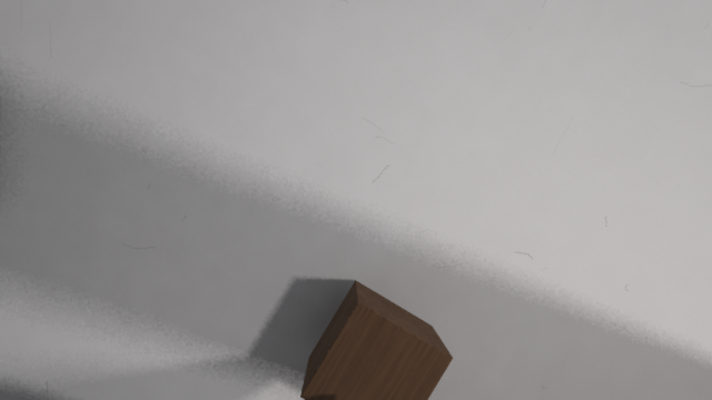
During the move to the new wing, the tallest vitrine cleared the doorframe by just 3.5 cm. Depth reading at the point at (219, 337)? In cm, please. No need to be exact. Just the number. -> 19
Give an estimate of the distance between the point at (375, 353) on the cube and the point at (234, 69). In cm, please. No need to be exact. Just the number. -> 13
